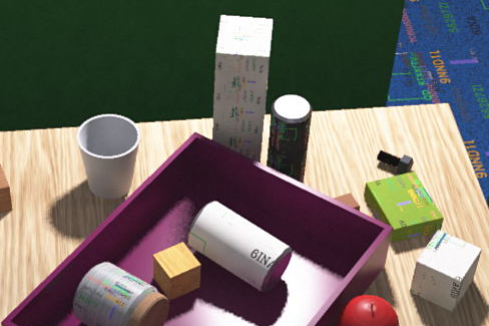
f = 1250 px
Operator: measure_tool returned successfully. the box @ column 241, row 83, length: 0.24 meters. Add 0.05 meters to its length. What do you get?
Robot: It works out to 0.29 meters.
